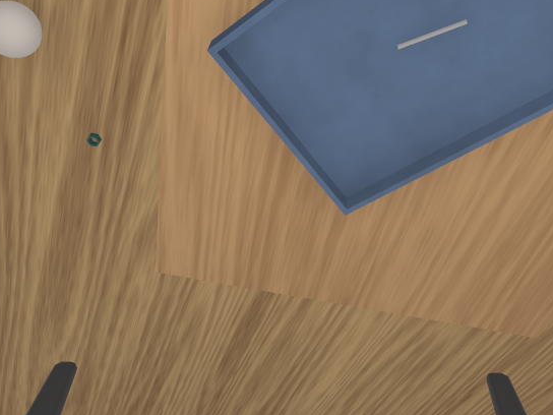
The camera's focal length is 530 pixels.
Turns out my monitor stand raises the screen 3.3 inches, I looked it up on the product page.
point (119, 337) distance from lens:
23.9 inches
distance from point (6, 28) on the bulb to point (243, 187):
8.2 inches
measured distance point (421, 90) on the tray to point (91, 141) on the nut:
10.5 inches
